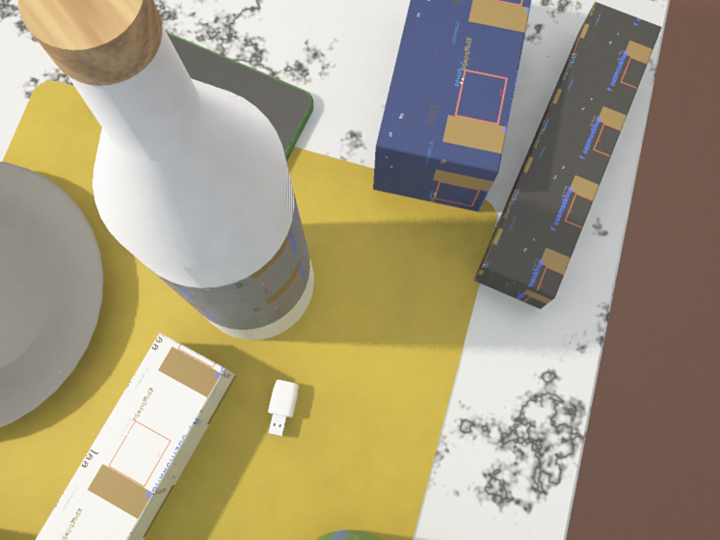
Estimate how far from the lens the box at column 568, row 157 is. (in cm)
About 44.6 cm

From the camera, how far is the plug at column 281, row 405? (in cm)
About 43.2 cm

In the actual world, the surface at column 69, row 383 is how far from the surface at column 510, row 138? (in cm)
About 32.7 cm

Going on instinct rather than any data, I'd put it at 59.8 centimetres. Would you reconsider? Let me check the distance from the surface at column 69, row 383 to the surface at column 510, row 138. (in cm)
About 32.7 cm

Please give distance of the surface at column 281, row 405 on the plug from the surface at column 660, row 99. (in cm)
About 122.9 cm

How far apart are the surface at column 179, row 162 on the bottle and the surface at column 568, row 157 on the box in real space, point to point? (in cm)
About 28.5 cm

